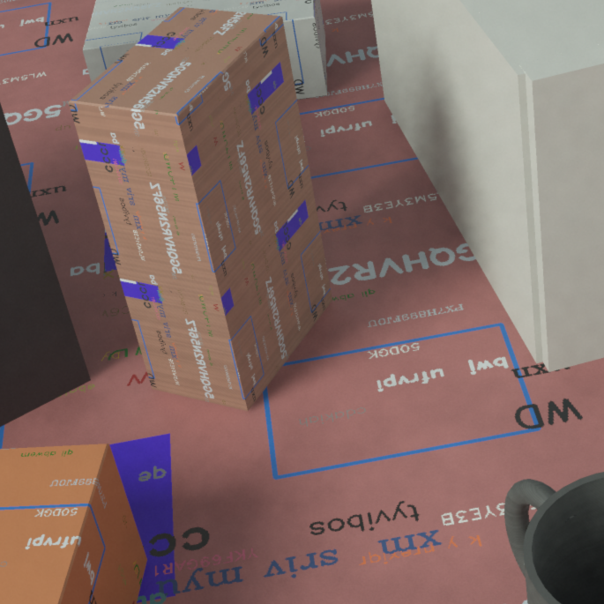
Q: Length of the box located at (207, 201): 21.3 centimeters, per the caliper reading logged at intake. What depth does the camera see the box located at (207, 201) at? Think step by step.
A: True size ≈ 21.3 cm (your figure)
Edge pixels: (168, 17), (237, 408)
Size in the image = √((237 - 168)² + (408 - 17)²) = 397 px
Focal length ≈ 1380 px
Depth = focal length · true size / size in the image = 1380 · 21.3 / 397 = 74.0 cm
